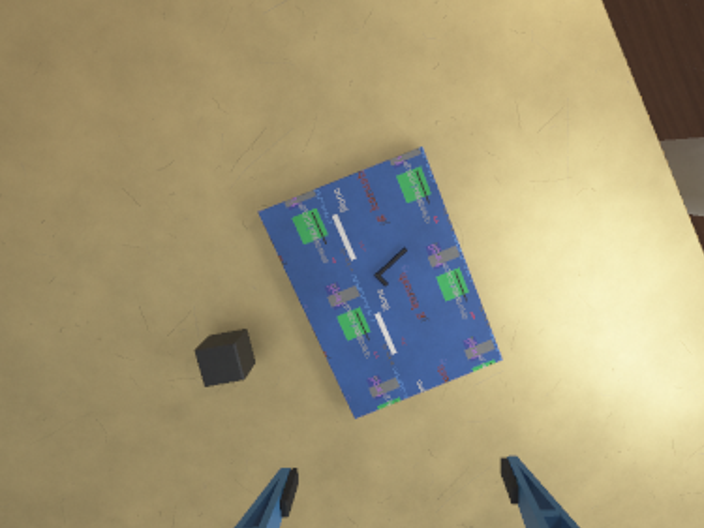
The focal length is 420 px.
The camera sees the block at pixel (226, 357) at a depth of 0.389 meters.
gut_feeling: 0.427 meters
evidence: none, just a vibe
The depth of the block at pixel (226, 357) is 0.389 meters.
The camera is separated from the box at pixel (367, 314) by 0.385 meters.
